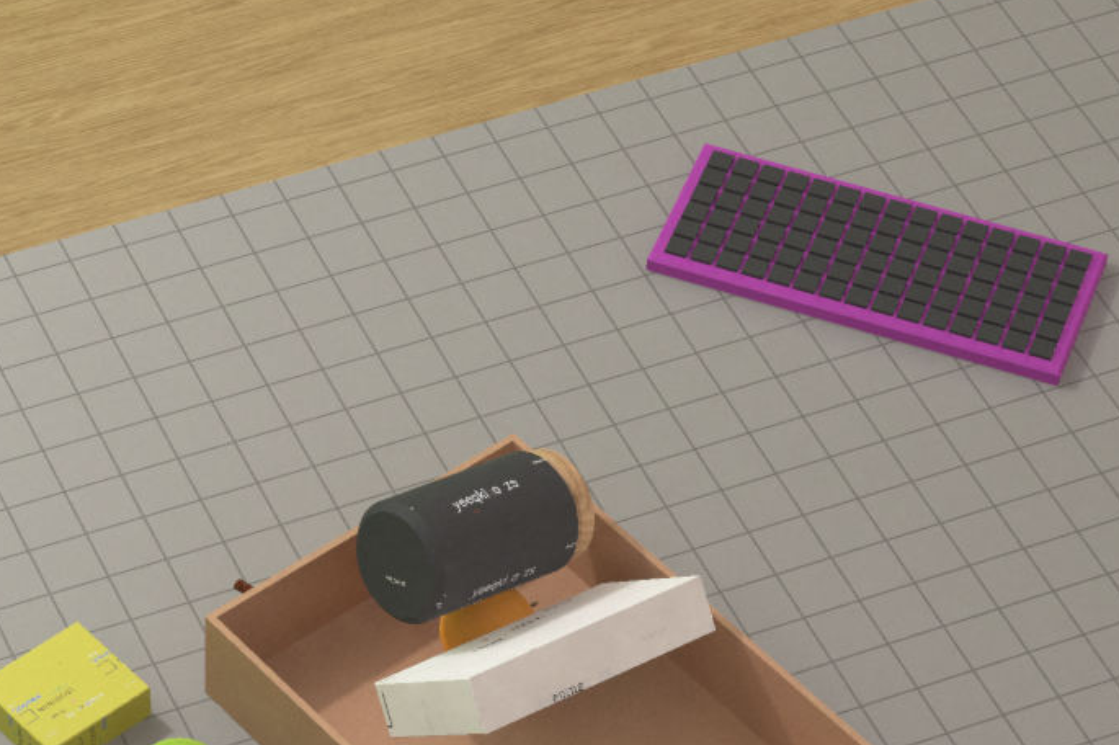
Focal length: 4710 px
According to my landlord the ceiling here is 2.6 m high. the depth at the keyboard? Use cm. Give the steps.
Real size ≈ 29.9 cm
Edge pixels: (674, 204), (1082, 319)
Size in pixels = √((1082 − 674)² + (319 − 204)²) = 424 px
Depth = focal length × real size / size in pixels = 4710 × 29.9 / 424 = 332.1 cm
